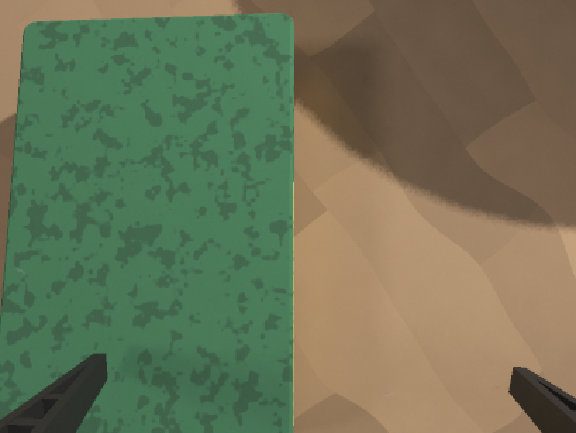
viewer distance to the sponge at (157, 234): 11.5 centimeters
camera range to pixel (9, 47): 15.9 centimeters
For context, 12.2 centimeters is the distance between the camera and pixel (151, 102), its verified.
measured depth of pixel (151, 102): 12.2 centimeters
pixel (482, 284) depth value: 14 centimeters
